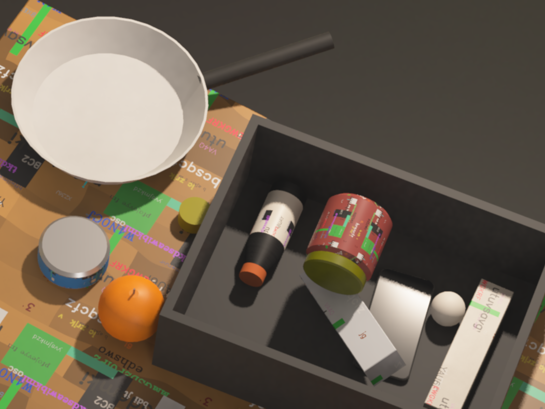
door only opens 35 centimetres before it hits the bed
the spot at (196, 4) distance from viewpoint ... 487 centimetres
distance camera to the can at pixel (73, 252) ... 370 centimetres
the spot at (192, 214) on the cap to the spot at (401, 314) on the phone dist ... 28 centimetres
